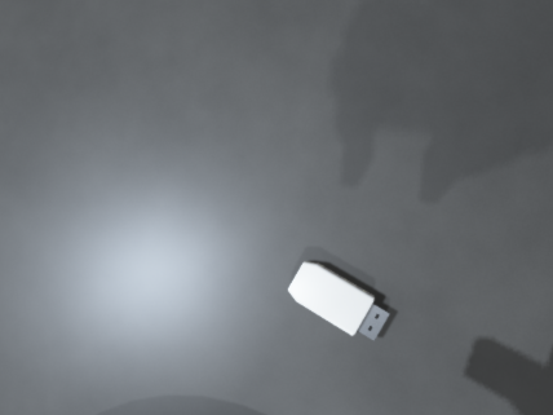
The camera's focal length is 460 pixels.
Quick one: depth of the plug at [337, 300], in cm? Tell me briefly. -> Along the camera's viewing axis, the plug at [337, 300] is 21 cm out.
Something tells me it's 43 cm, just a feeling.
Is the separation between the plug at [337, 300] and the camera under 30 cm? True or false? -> True
